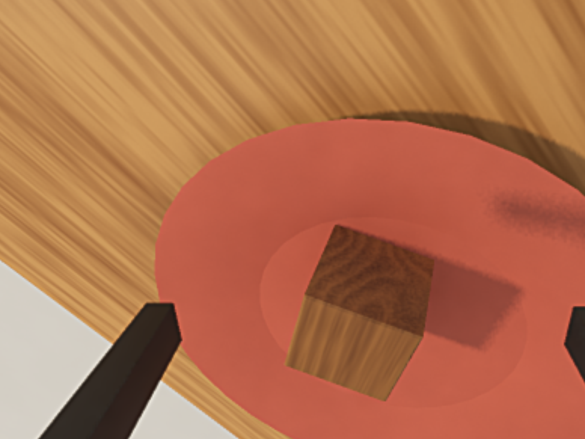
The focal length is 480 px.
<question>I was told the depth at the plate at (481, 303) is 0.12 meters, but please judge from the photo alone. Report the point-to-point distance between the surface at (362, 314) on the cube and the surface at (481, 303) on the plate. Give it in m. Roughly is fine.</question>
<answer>0.07 meters.</answer>
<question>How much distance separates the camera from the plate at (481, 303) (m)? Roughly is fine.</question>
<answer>0.21 meters.</answer>
